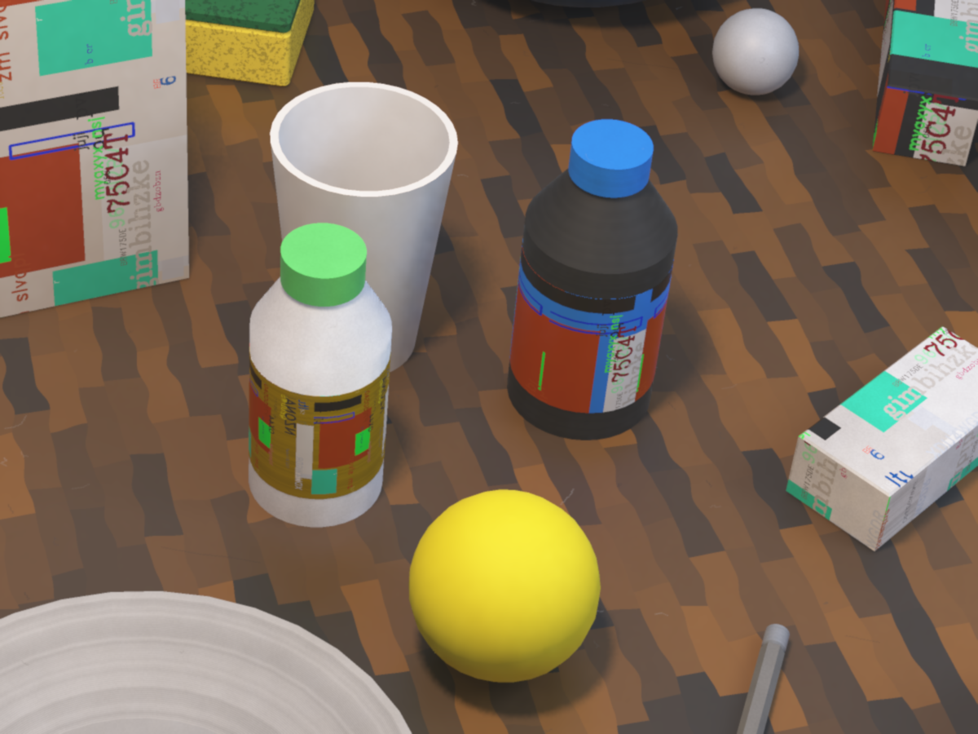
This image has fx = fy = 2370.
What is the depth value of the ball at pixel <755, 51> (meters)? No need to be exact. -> 1.08 meters
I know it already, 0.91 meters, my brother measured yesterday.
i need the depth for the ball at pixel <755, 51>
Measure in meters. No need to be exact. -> 0.91 meters
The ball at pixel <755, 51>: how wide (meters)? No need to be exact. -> 0.03 meters
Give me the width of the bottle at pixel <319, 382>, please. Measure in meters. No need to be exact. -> 0.04 meters
